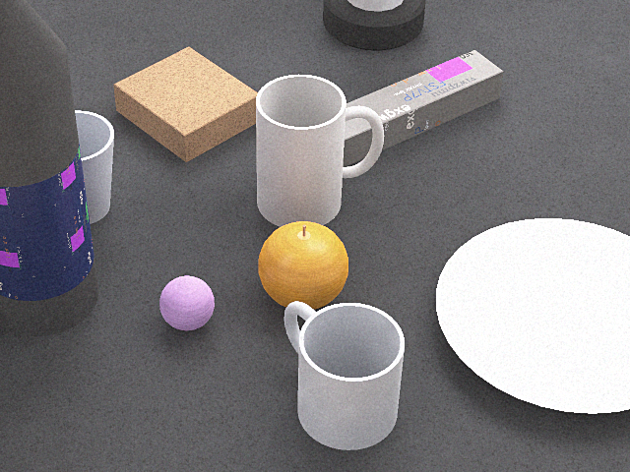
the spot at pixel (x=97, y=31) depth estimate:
1.312 m
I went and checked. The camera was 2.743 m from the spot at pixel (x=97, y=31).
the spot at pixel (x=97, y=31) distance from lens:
2.743 m
